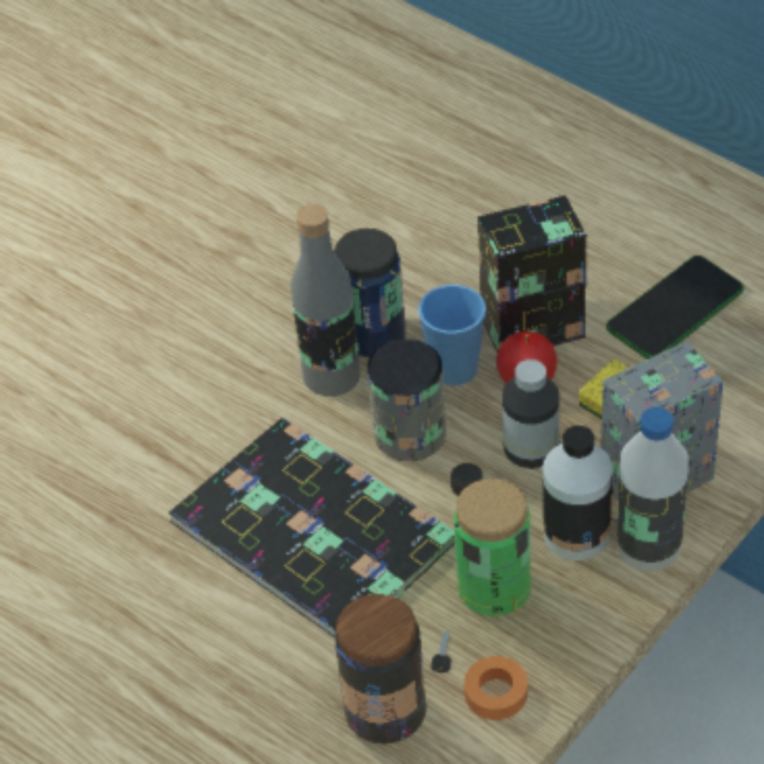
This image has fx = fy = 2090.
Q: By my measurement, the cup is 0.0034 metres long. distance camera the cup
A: Roughly 2.19 metres
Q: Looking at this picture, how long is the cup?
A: About 0.1 metres, going by the photo. Is 0.0034 metres a typo?
